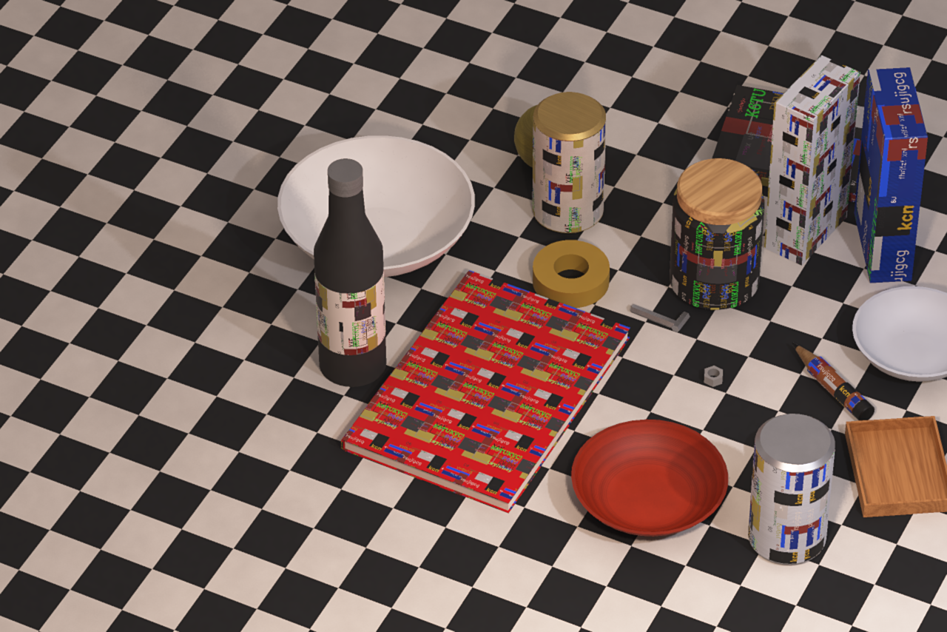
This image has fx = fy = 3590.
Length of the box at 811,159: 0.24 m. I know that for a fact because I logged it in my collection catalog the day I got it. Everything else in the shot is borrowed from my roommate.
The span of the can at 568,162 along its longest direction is 0.16 m.
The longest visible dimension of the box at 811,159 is 0.24 m.
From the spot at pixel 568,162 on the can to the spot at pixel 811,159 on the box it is 0.27 m.
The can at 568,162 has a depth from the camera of 3.97 m.
